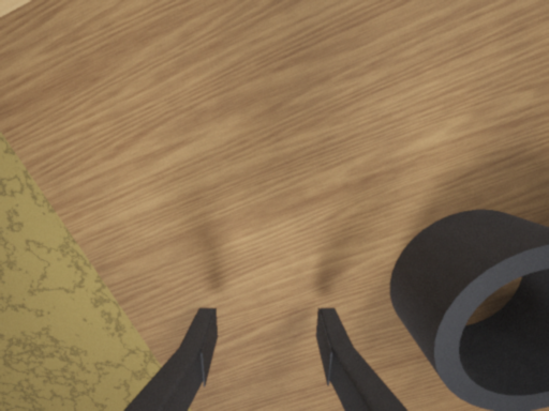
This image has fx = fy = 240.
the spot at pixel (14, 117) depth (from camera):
134 mm.
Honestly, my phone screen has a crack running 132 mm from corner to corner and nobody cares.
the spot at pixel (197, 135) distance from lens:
137 mm.
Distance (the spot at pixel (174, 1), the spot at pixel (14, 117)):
109 mm.
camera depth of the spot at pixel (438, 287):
122 mm.
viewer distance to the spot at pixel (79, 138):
138 mm.
